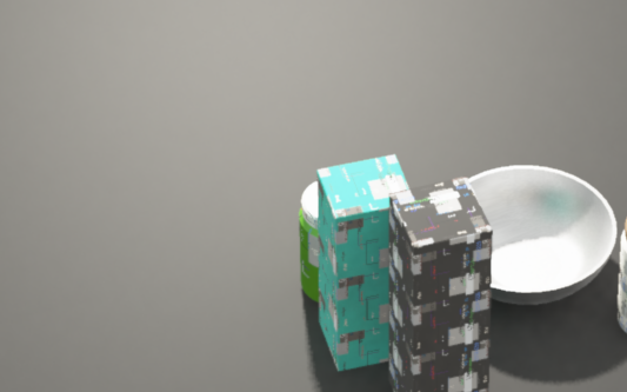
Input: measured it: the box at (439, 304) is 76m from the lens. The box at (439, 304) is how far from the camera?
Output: About 3.41m, going by the photo. Is 76m a typo?
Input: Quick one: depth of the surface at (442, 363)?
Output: 3.46m
